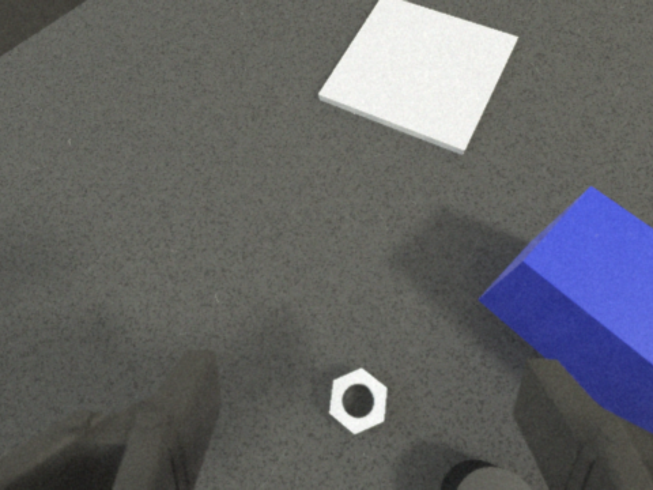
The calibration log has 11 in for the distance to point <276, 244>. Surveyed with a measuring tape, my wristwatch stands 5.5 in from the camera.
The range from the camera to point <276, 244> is 11 in.
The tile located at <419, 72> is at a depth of 12.5 in.
